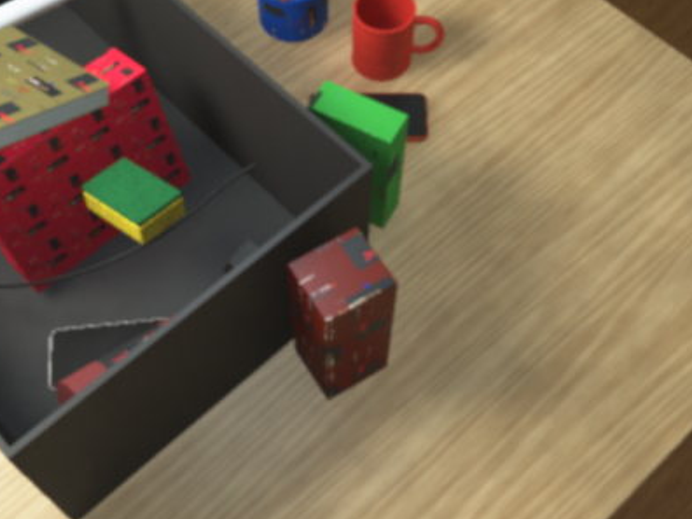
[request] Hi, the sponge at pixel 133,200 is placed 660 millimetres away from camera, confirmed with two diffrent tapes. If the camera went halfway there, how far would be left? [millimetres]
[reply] 330 millimetres
